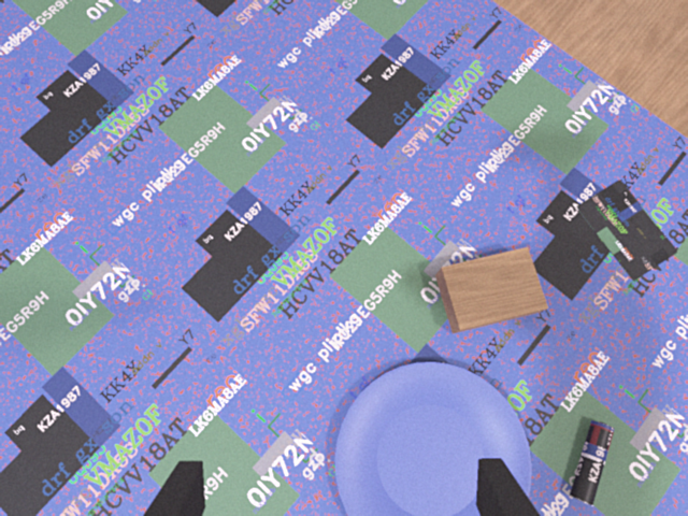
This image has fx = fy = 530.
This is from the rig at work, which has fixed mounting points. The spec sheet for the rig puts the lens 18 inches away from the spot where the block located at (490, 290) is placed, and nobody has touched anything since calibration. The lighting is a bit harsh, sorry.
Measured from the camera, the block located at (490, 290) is 18 inches away.
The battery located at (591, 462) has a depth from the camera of 17.2 inches.
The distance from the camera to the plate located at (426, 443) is 17.8 inches.
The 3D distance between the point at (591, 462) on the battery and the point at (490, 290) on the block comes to 6.4 inches.
